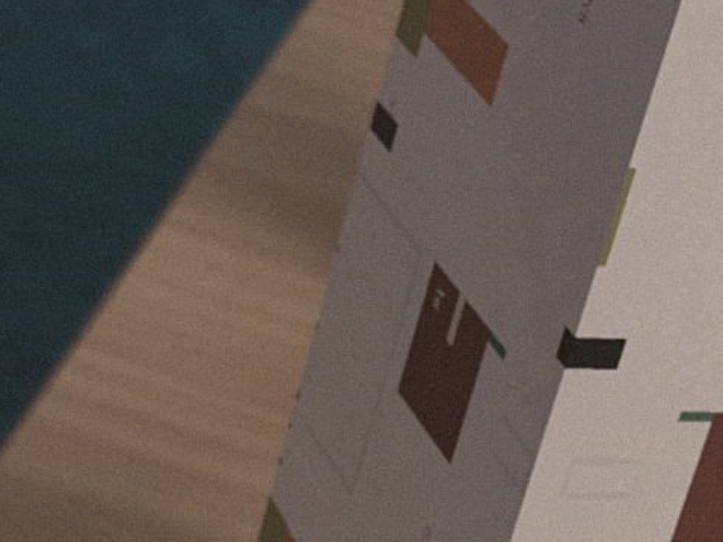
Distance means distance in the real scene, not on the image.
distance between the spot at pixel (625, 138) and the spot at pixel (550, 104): 19mm.
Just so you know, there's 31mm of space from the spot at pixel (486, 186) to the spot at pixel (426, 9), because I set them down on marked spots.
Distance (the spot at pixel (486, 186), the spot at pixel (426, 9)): 31mm.
